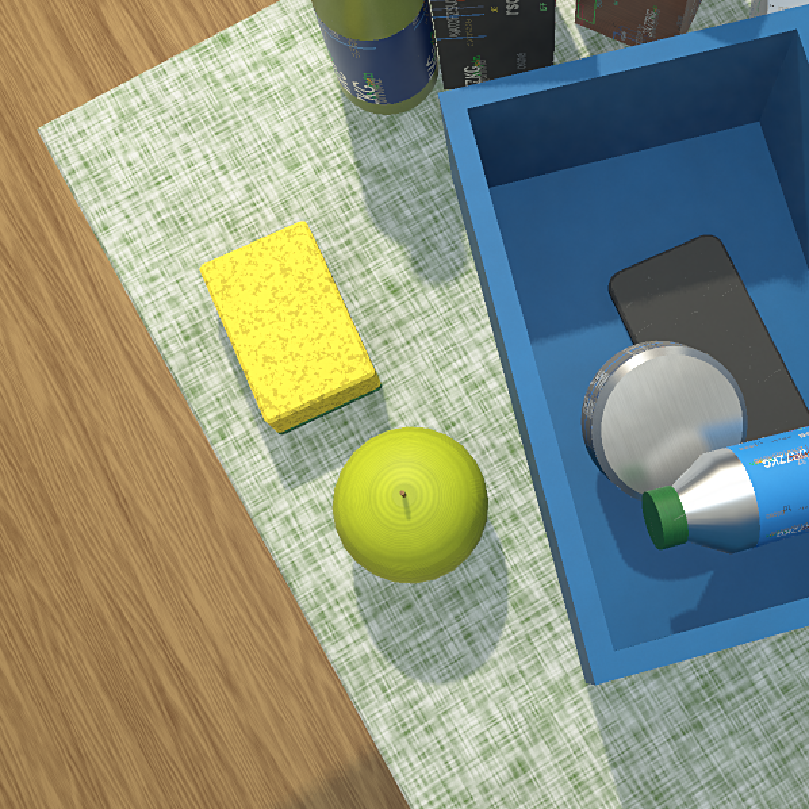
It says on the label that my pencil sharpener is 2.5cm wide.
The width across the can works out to 8cm.
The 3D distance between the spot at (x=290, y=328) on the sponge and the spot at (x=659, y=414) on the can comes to 21cm.
